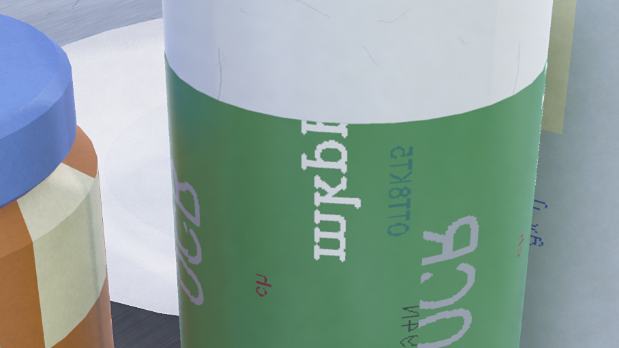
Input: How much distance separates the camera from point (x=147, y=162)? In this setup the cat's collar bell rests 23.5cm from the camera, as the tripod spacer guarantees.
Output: 40.4cm
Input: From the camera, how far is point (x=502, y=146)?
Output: 18.3cm
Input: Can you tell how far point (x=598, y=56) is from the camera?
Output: 21.6cm
